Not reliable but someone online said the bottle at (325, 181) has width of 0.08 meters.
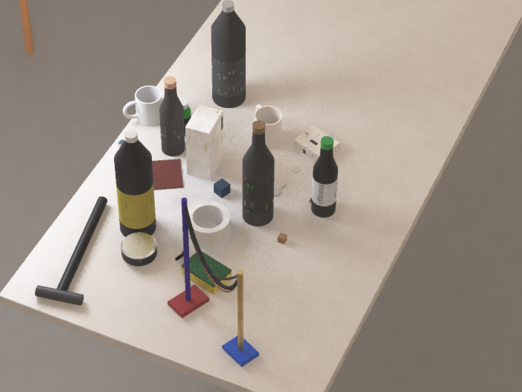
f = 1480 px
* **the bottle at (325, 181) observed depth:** 3.5 meters
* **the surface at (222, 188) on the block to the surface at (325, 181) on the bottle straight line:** 0.27 meters
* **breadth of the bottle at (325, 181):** 0.06 meters
